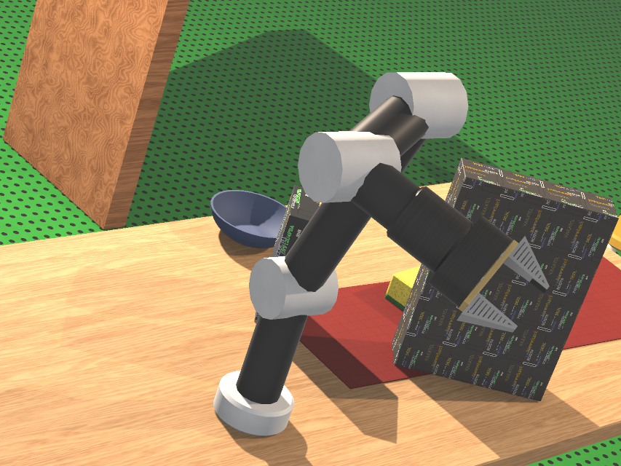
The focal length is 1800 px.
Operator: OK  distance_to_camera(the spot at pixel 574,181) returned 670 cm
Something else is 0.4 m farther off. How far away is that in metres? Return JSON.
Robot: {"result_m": 7.1}
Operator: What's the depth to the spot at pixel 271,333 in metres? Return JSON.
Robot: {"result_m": 2.53}
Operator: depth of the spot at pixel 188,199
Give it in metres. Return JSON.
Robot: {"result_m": 5.63}
